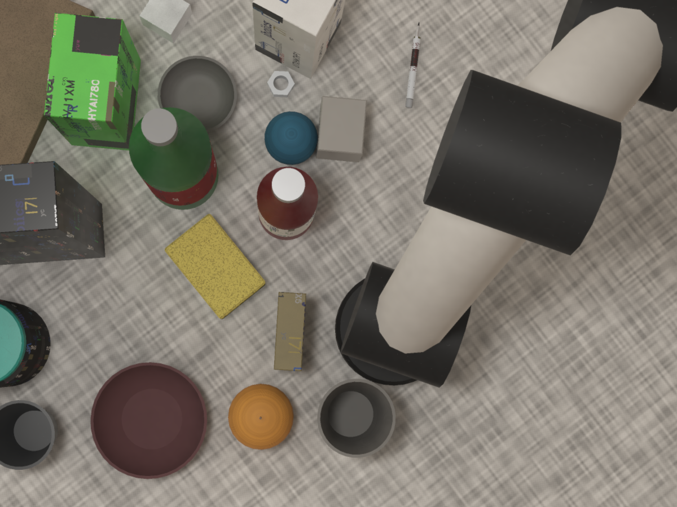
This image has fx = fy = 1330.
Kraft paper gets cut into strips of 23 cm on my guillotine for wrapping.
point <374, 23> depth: 145 cm.
